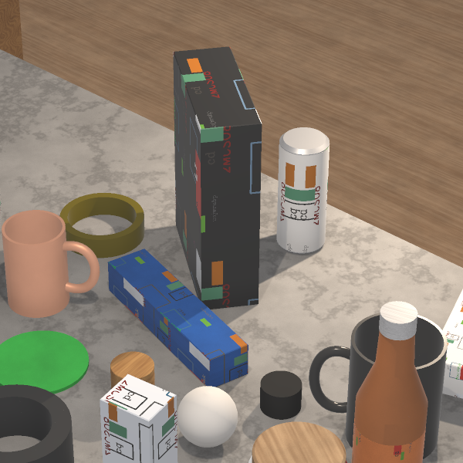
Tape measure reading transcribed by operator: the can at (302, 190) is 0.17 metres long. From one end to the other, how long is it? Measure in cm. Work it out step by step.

Real size = 17.0 cm (from the question)
No estimate is needed, so the answer is 17.0 cm.
